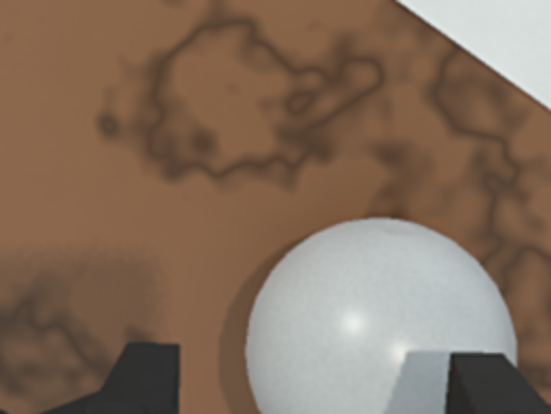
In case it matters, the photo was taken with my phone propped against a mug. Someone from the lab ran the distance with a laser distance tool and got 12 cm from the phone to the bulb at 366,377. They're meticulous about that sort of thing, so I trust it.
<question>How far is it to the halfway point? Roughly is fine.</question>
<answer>6 cm</answer>
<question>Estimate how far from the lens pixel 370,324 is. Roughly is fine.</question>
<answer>12 cm</answer>
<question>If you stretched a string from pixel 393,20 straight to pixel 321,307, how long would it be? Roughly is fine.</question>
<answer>4 cm</answer>
